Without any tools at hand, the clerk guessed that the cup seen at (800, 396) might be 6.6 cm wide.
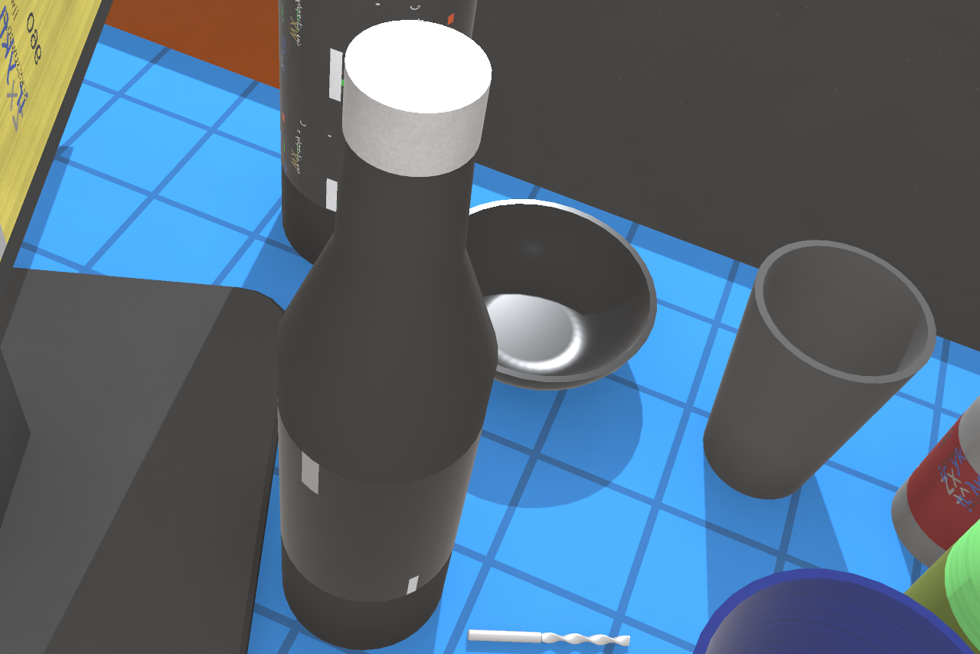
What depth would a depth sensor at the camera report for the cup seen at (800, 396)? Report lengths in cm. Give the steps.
Physical size ≈ 6.0 cm
Opposite edges: (745, 309), (861, 426)
Size in pixels = √((861 − 745)² + (426 − 309)²) = 165 px
Focal length ≈ 1060 px
Depth = focal length × physical size / size in pixels = 1060 × 6.0 / 165 = 38.5 cm
